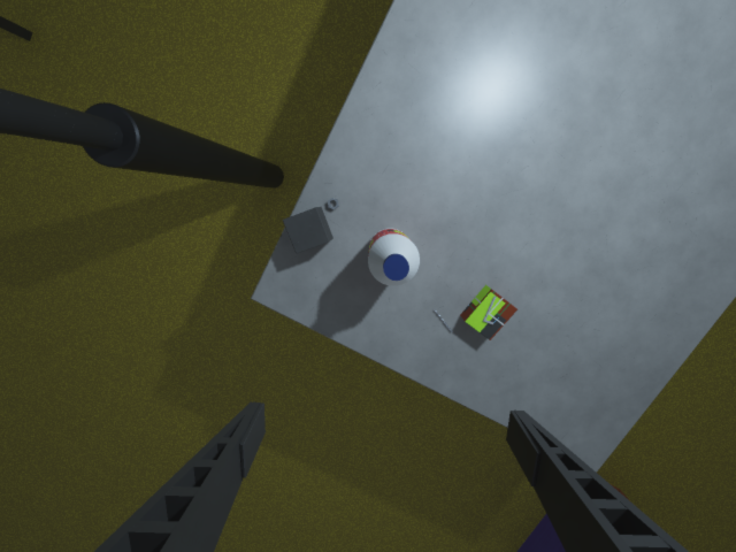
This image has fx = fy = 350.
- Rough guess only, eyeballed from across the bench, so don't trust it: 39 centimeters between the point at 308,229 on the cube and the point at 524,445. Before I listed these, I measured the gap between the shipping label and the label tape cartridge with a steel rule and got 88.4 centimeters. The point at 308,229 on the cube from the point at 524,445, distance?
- 42.3 centimeters
